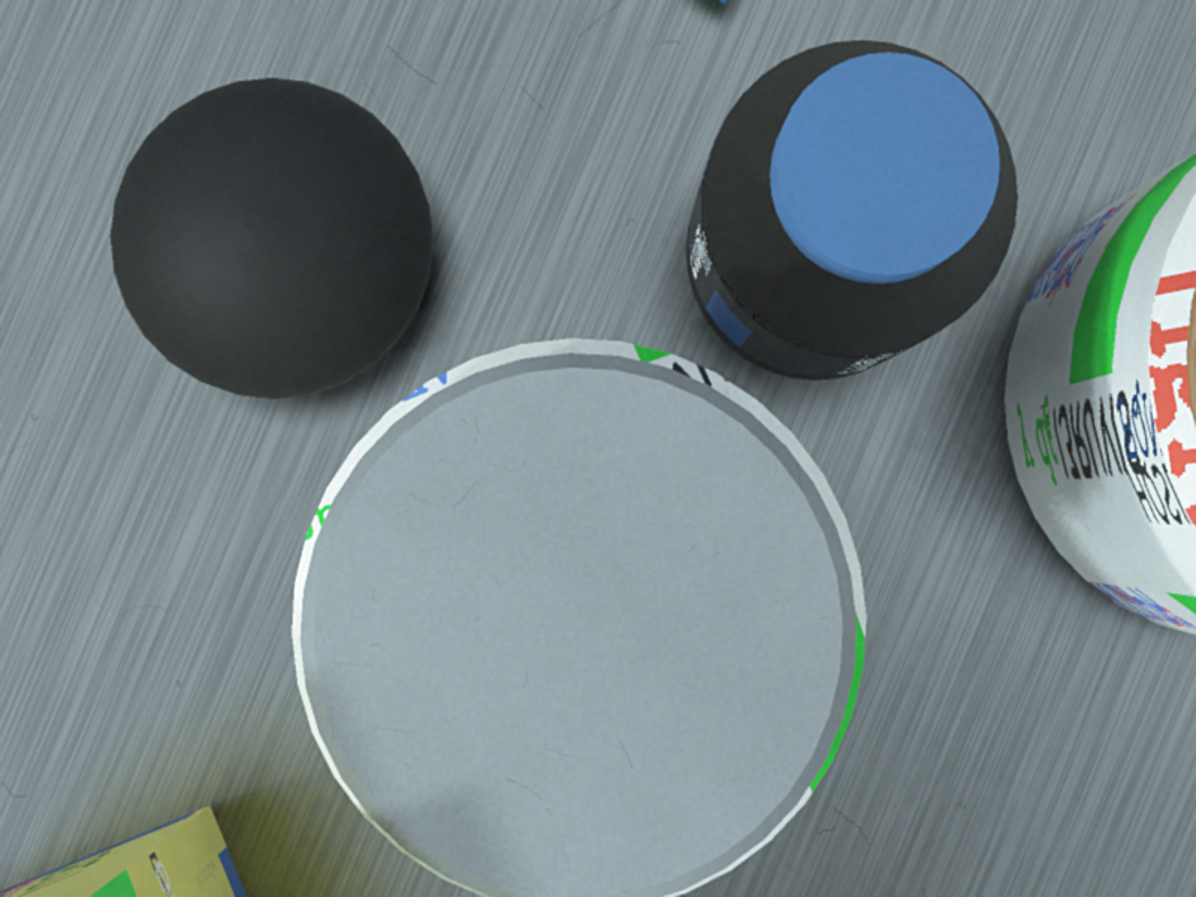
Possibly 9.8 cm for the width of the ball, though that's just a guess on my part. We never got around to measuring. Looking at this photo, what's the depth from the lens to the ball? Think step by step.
Real size ≈ 5.2 cm
Edges: (119, 289), (421, 188)
Size in the image = √((421 − 119)² + (289 − 188)²) = 318 px
Focal length ≈ 2570 px
Depth = focal length × real size ÷ size in the image = 2570 × 5.2 ÷ 318 = 42.0 cm
